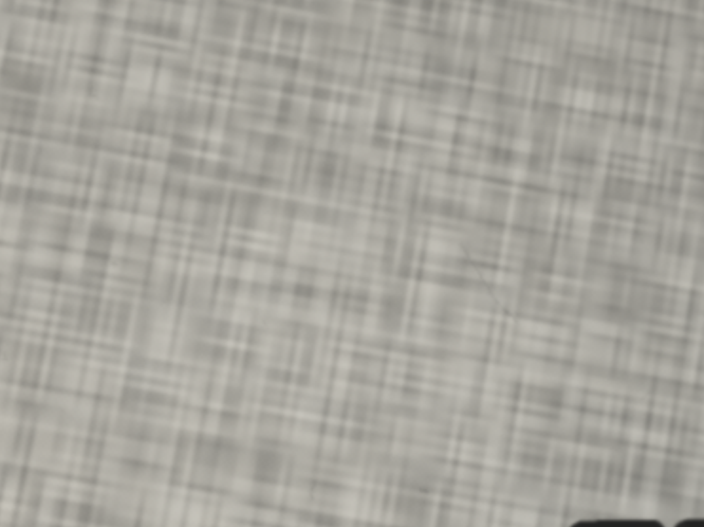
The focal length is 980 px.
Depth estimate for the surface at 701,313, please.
Around 10.2 inches.
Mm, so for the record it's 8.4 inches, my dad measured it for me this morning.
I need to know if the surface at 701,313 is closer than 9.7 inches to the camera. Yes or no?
Yes.
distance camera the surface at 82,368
That's 7.7 inches.
